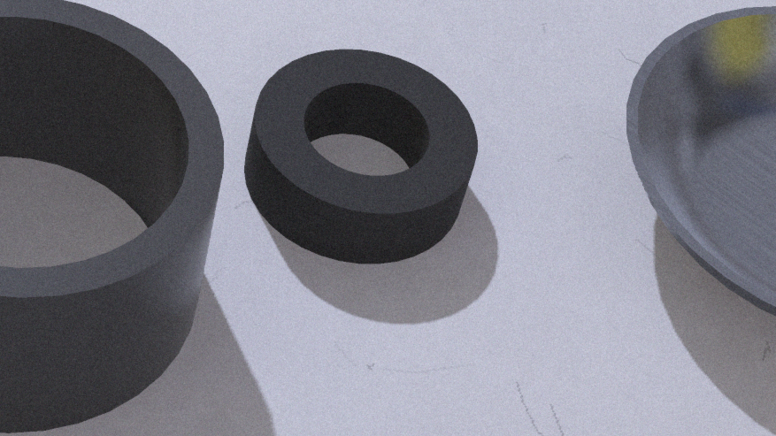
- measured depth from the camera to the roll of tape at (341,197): 49.8 cm
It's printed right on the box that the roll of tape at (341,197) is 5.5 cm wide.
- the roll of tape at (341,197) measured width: 5.5 cm
